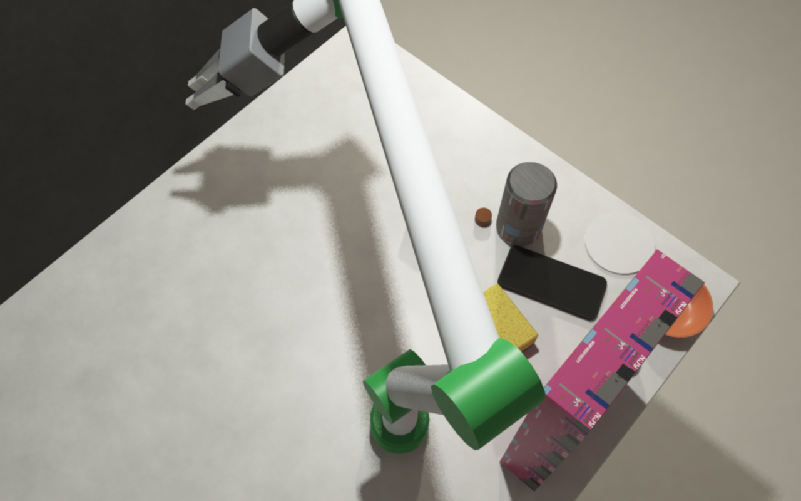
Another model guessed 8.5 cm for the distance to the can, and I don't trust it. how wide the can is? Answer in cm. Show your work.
Distance from the camera ≈ 99.7 cm
Endpoints: (502, 198), (549, 209)
Span in the image = √((549 - 502)² + (209 - 198)²) = 48 px
Focal length ≈ 760 px
True span = distance from the camera · span in the image / focal length = 99.7 · 48 / 760 = 6.3 cm
